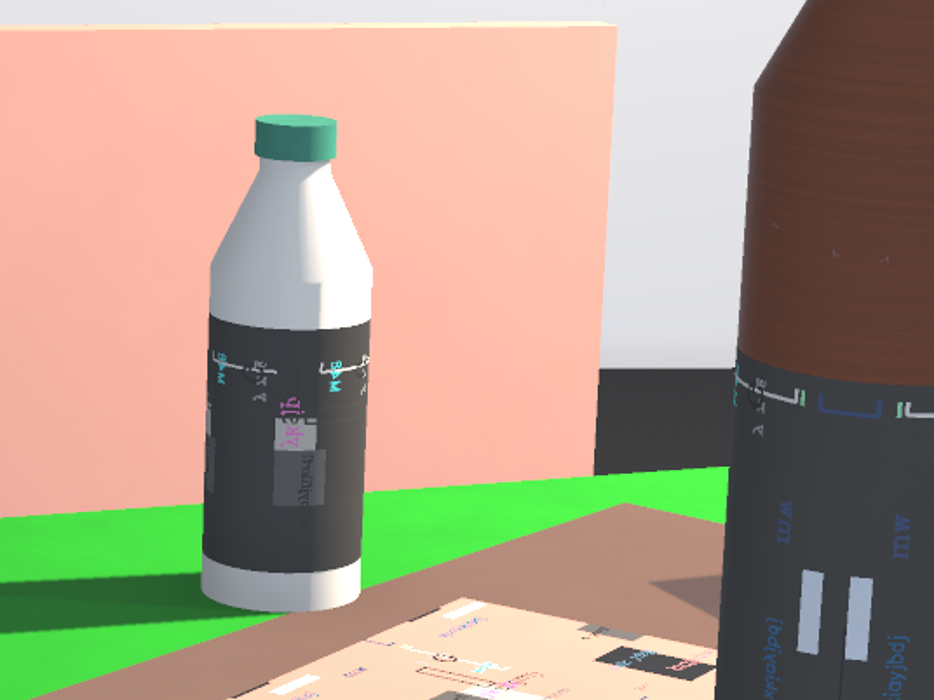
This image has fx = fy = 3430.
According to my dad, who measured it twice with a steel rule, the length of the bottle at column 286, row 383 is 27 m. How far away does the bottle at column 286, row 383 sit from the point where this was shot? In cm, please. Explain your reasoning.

27 m can't be right, so I'll go by the picture.
Actual span ≈ 18.3 cm
Edge pixels: (279, 612), (296, 116)
Apparent span = sqrt((296 - 279)^2 + (612 - 116)^2) = 496 px
Depth = focal length * actual span / apparent span = 3430 * 18.3 / 496 = 126.6 cm
